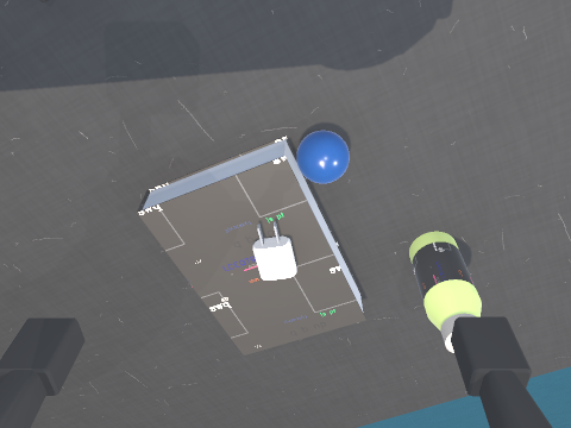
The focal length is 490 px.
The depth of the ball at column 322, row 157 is 35 centimetres.
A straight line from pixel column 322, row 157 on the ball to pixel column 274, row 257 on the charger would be 9 centimetres long.
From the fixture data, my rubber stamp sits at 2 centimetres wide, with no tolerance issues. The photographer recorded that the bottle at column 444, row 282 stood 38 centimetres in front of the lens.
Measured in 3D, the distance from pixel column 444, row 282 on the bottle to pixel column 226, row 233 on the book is 18 centimetres.
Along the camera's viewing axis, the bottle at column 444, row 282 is 38 centimetres out.
